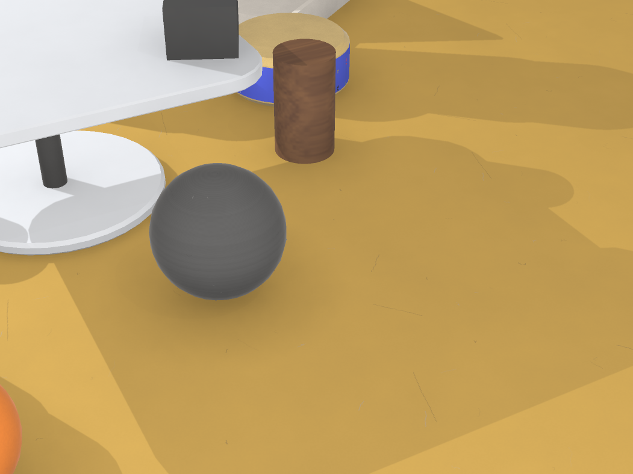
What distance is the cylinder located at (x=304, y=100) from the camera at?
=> 22.9 inches.
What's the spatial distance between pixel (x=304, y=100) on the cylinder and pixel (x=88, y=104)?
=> 6 inches.
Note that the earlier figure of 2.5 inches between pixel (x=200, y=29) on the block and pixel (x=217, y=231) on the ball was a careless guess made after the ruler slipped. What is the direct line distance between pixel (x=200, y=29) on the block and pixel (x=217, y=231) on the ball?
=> 4.4 inches.
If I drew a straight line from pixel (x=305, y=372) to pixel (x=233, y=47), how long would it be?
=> 6.7 inches.
